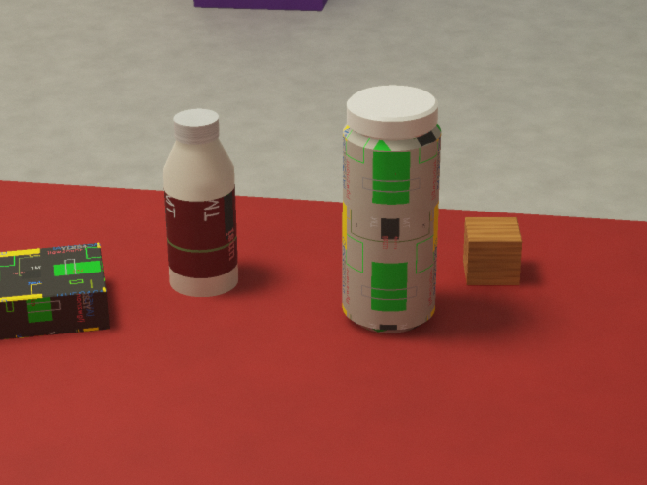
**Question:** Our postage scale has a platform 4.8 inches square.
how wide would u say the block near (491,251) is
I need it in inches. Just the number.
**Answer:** 1.5

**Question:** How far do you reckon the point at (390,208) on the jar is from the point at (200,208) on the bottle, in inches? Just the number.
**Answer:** 5.4

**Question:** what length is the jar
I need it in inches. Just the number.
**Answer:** 6.3

